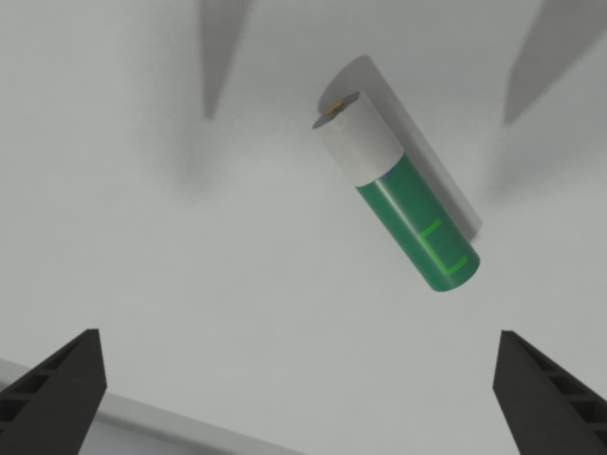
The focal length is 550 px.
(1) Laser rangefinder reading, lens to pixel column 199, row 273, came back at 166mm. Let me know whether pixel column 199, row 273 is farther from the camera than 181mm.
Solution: No
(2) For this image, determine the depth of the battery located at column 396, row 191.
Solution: Approx. 139mm
